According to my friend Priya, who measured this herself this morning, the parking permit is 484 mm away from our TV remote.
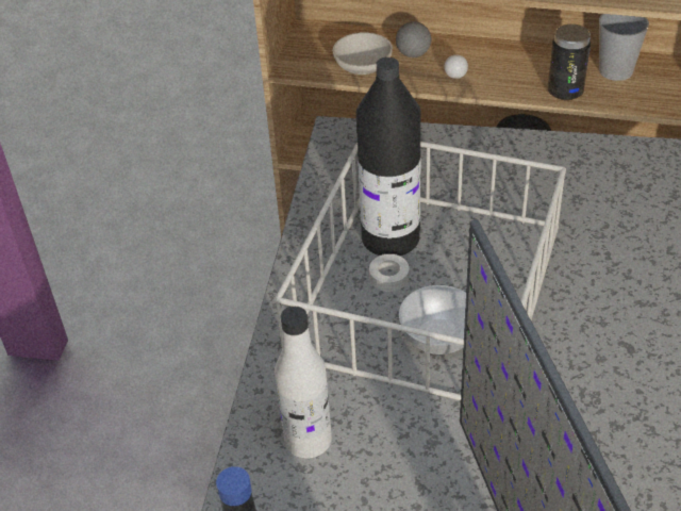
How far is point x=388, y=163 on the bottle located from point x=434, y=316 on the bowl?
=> Roughly 221 mm.
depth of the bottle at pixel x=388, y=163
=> Roughly 1446 mm.
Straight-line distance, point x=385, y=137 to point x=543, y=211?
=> Roughly 339 mm.
